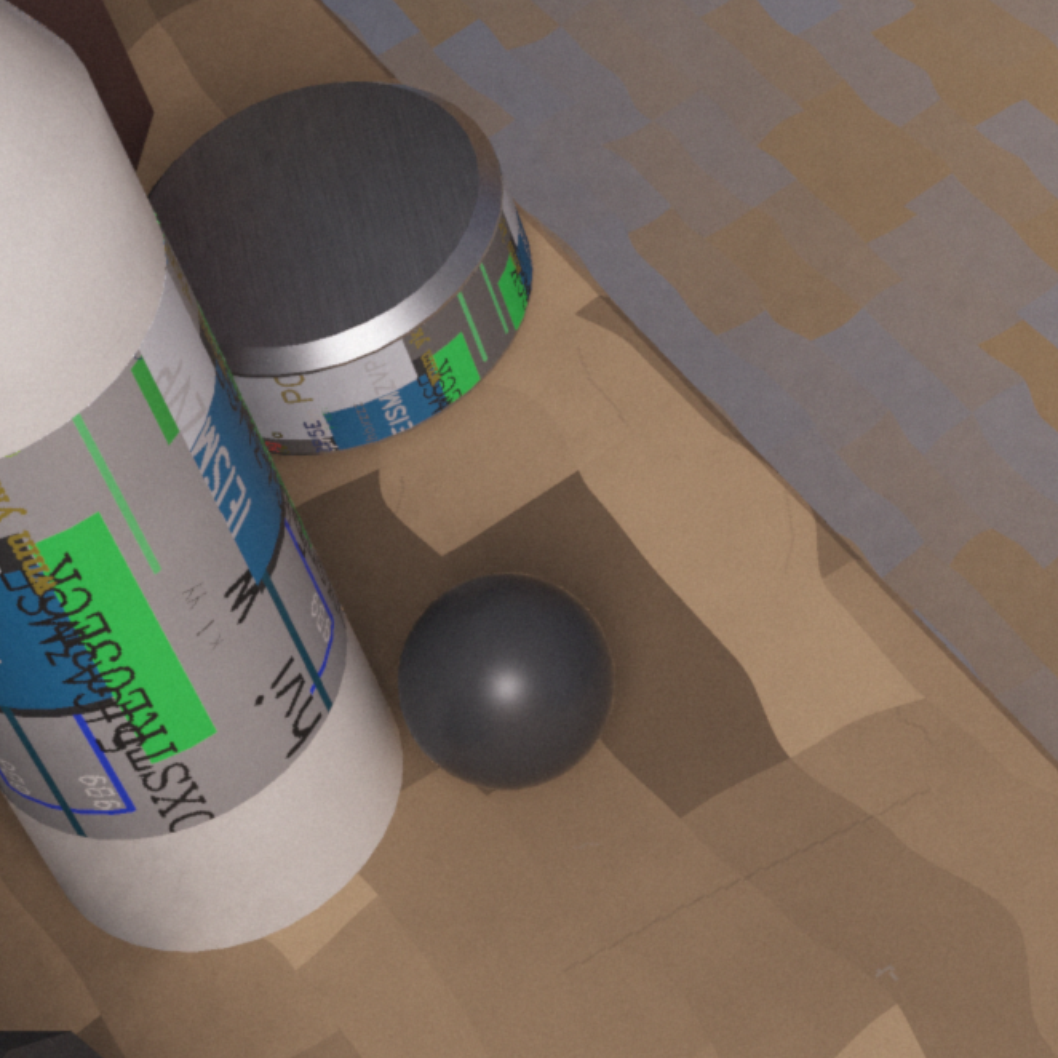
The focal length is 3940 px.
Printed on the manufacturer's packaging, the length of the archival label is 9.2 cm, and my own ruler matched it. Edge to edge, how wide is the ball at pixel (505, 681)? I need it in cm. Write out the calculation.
Distance ≈ 76.2 cm
Endpoints: (398, 681), (614, 681)
Span in the image = 614 − 398 = 216 px
Physical span = distance × span in the image ÷ focal length = 76.2 × 216 ÷ 3940 = 4.2 cm
